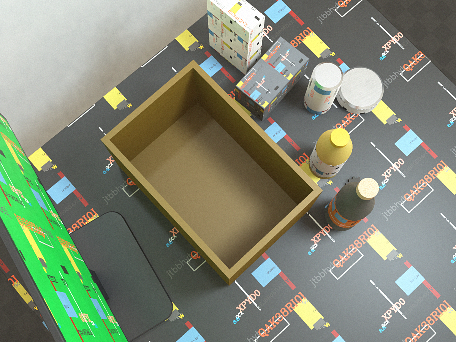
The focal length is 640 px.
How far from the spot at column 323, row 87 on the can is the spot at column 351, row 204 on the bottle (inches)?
Approximately 8.4 inches.
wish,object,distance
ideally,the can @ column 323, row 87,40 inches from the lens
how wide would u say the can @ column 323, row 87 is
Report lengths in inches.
Approximately 2 inches.
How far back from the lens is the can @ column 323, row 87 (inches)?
Approximately 42.4 inches.
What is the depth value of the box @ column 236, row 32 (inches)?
Approximately 42.5 inches.
